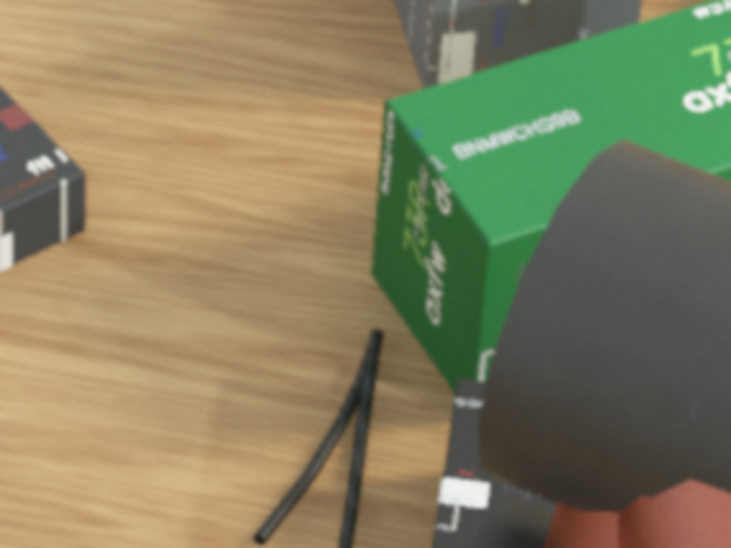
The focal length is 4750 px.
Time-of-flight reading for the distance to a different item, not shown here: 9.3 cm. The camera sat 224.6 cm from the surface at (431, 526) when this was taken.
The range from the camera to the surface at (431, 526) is 224.6 cm.
